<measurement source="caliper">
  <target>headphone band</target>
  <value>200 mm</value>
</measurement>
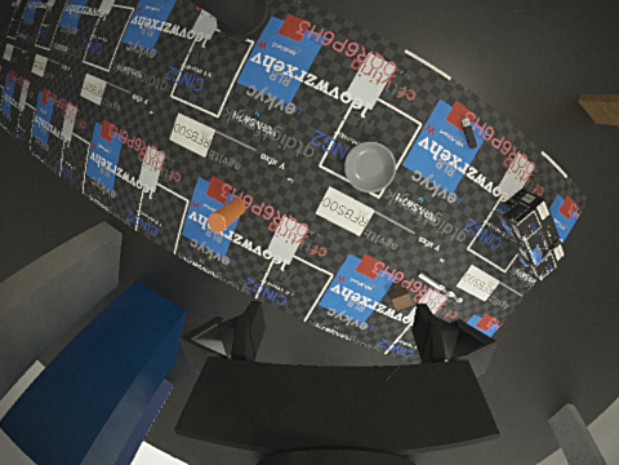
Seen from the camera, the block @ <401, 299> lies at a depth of 486 mm.
